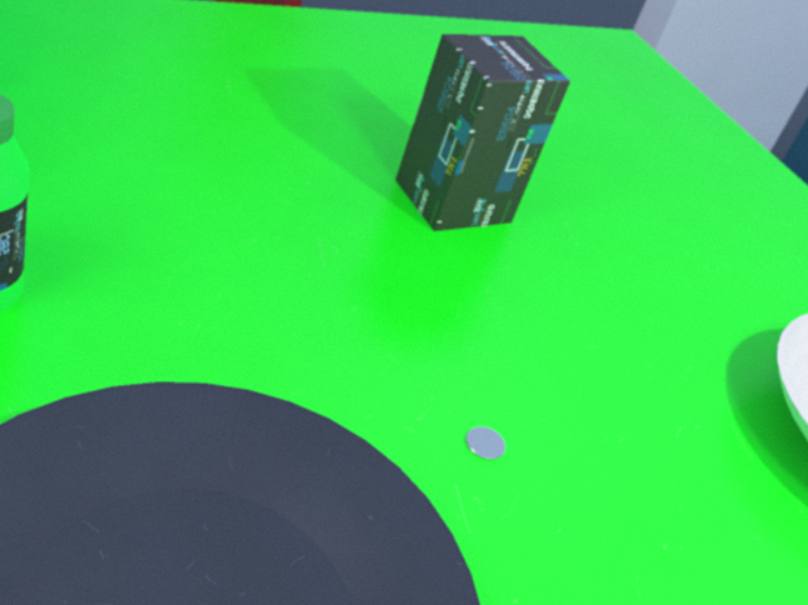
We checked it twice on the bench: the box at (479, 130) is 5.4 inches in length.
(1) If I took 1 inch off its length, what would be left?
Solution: 4.4 inches
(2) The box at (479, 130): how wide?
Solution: 3.5 inches
